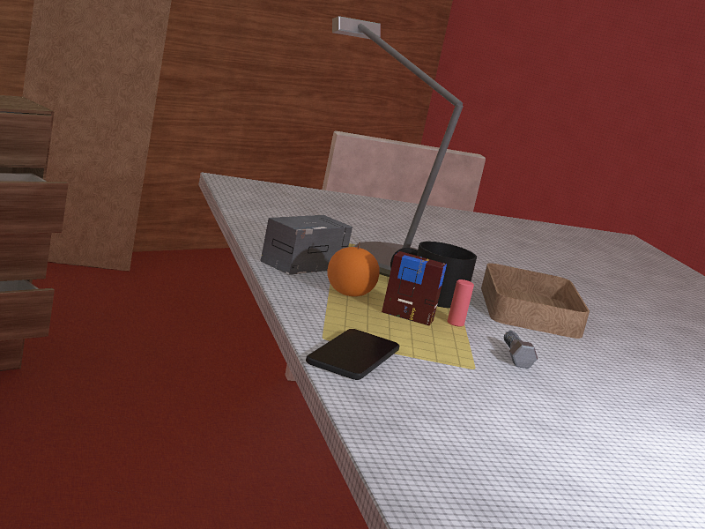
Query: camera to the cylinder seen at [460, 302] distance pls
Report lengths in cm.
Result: 153.9 centimetres
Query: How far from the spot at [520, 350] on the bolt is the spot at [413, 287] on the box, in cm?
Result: 18.4 centimetres
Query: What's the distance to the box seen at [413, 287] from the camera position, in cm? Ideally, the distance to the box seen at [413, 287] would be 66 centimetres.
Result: 152 centimetres
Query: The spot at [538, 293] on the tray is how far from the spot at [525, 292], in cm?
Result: 2.1 centimetres
